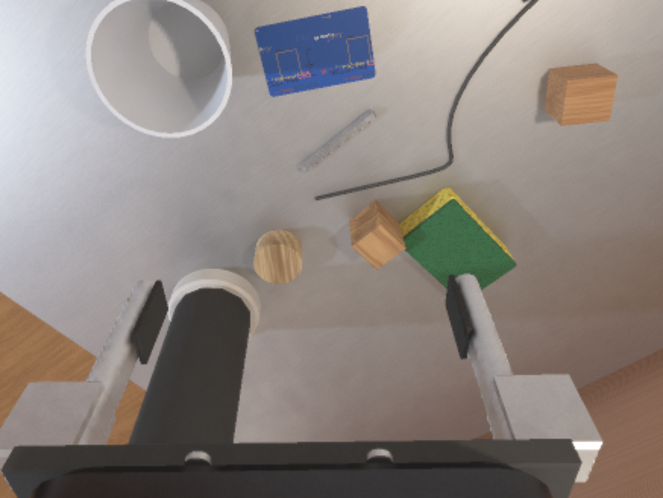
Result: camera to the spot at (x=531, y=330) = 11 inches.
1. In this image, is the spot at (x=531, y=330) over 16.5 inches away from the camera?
No
